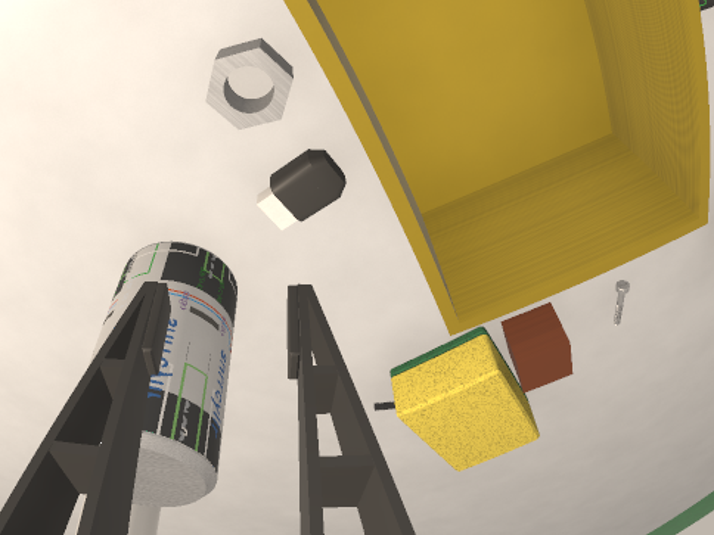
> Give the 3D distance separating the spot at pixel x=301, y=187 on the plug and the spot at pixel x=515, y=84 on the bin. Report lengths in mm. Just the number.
110
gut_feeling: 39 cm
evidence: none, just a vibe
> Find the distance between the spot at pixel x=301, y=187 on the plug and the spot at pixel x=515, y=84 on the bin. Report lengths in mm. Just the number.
110
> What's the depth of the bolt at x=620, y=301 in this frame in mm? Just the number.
311
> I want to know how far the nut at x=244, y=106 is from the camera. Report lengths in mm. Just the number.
200
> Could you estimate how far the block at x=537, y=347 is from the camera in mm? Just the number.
293
